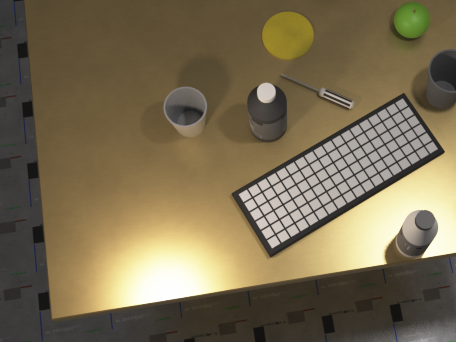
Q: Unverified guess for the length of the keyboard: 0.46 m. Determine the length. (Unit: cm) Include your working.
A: Distance: about 157.3 cm
Endpoints: (250, 225), (423, 121)
Apparent span = sqrt((423 - 250)^2 + (225 - 121)^2) = 202 px
Focal length: about 900 px
Actual span = distance * apparent span / focal length = 157.3 * 202 / 900 = 35.3 cm
